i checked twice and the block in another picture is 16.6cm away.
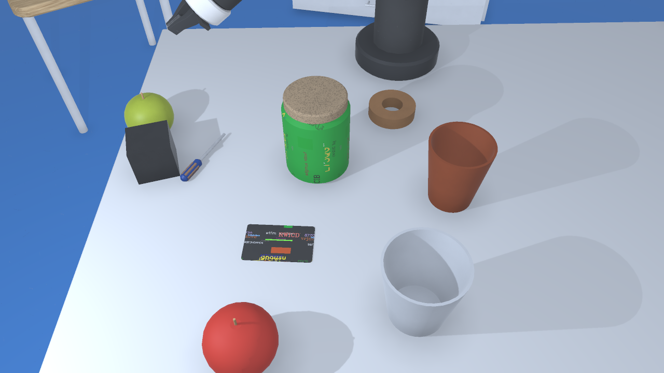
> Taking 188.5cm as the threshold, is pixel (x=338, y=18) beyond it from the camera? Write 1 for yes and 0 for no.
1
